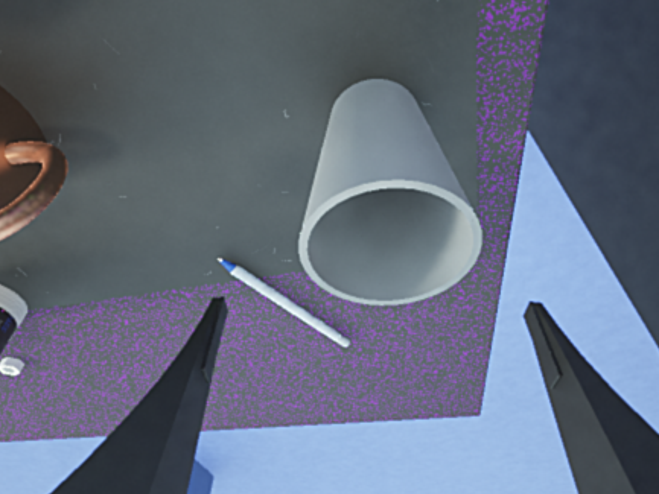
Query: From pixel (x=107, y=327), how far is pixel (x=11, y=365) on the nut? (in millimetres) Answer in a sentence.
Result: The straight-line distance between pixel (x=11, y=365) on the nut and pixel (x=107, y=327) is 118 mm.
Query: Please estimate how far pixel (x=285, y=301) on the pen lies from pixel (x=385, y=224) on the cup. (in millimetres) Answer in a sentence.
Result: The segment joining pixel (x=285, y=301) on the pen and pixel (x=385, y=224) on the cup has a length of 149 mm.
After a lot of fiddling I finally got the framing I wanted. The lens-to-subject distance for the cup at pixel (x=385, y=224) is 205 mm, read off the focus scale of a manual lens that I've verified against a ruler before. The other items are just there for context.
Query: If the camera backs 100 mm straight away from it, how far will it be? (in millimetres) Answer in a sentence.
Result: That comes to 305 mm.
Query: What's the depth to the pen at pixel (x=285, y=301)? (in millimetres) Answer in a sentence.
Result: The z-distance from the camera to the pen at pixel (x=285, y=301) is 331 mm.
